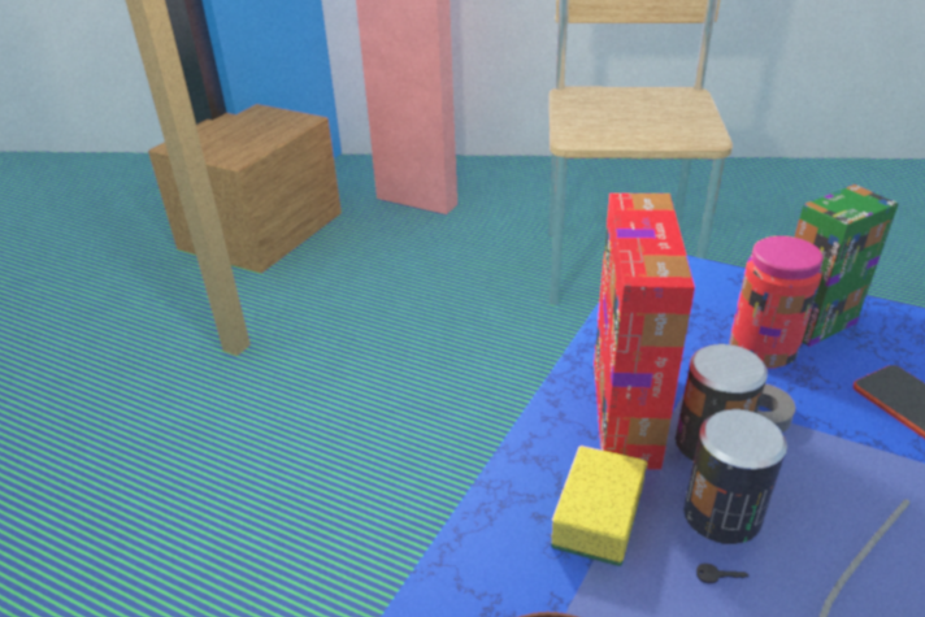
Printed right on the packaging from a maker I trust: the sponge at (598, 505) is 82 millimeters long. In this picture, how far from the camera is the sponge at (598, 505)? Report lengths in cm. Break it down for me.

Real span = 8.2 cm (given)
Opposite edges: (583, 557), (611, 454)
Span in the image = sqrt((611 - 583)**2 + (557 - 454)**2) = 107 px
Focal length ~ 800 px
Distance from the camera = focal length * real span / span in the image = 800 * 8.2 / 107 = 61.3 cm
